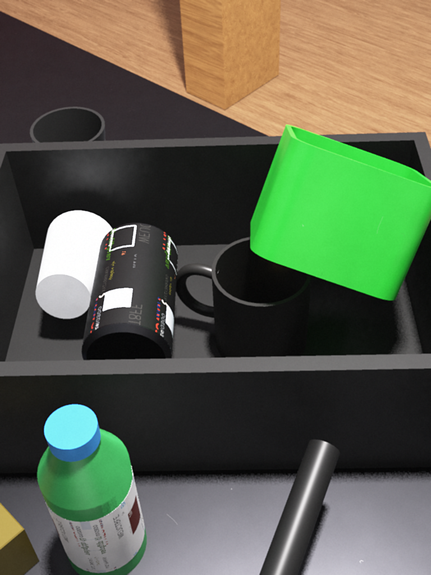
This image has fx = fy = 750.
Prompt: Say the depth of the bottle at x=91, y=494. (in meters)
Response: 0.435

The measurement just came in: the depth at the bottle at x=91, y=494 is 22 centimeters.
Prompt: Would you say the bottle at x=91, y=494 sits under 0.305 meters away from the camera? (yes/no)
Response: yes

